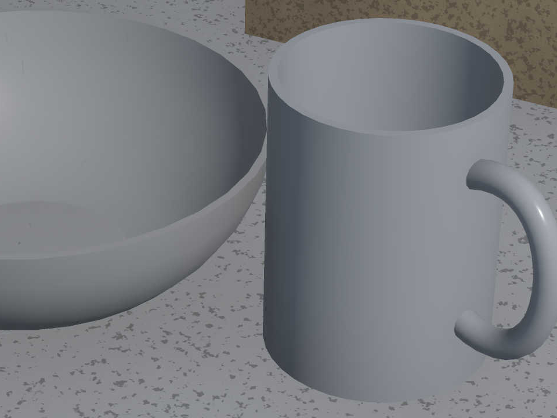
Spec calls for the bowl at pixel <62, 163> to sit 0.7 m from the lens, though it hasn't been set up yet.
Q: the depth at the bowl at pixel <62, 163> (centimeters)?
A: 79.4cm
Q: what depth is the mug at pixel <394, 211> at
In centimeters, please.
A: 65cm
